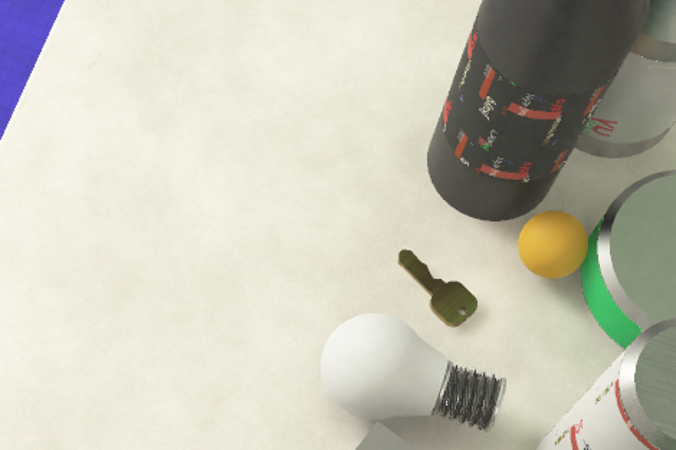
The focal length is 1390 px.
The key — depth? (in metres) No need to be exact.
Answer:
0.63
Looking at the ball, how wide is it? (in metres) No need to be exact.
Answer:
0.03
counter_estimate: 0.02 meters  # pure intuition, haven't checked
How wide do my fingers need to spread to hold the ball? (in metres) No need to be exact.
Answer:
0.03
